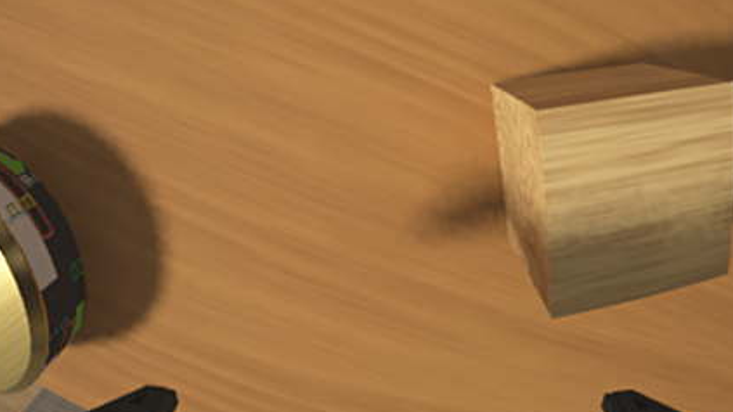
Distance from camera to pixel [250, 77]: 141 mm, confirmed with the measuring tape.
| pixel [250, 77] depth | 141 mm |
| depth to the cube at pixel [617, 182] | 99 mm |
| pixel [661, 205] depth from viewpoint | 100 mm |
